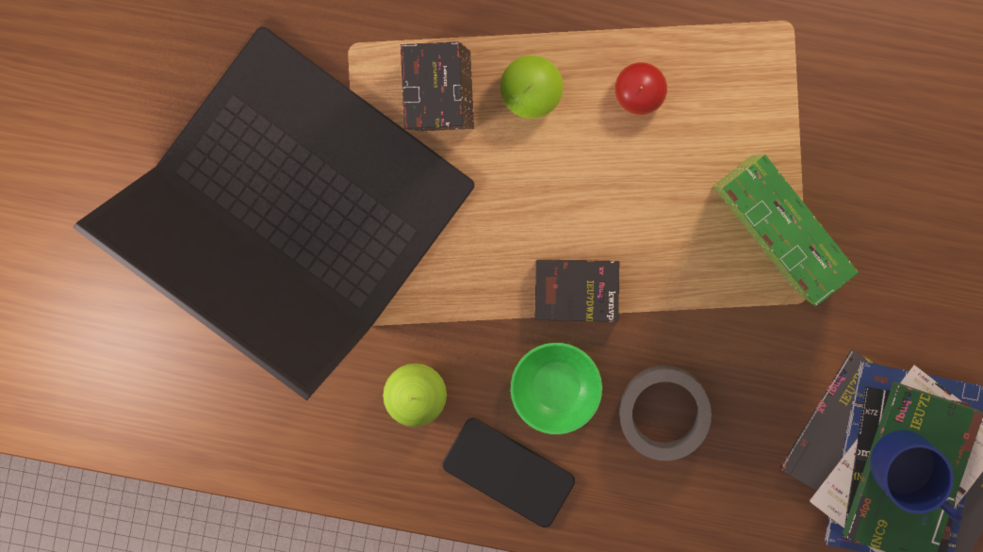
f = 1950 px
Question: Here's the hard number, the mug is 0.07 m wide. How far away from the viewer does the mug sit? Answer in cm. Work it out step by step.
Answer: Physical span = 7.0 cm (given)
Endpoints: (895, 504), (943, 456)
Apparent span = √((943 - 895)² + (504 - 456)²) = 68 px
Distance = focal length · physical span / apparent span = 1950 · 7.0 / 68 = 200.7 cm
